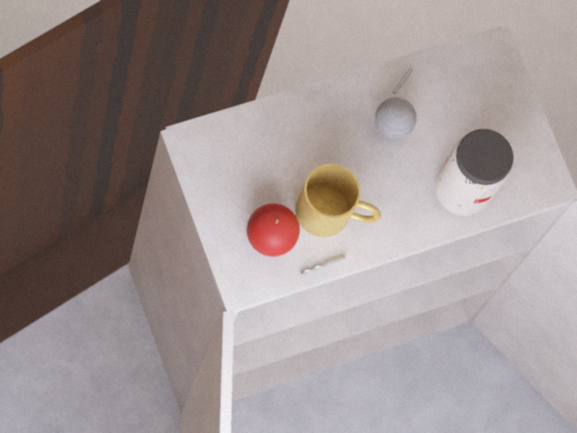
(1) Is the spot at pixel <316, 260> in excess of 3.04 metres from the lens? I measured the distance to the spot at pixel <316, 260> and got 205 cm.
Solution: no
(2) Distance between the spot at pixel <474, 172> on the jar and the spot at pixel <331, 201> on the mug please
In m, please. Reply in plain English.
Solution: It comes to 0.15 metres.
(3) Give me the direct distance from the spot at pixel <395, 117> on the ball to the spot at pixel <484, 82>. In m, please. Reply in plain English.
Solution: It comes to 0.12 metres.
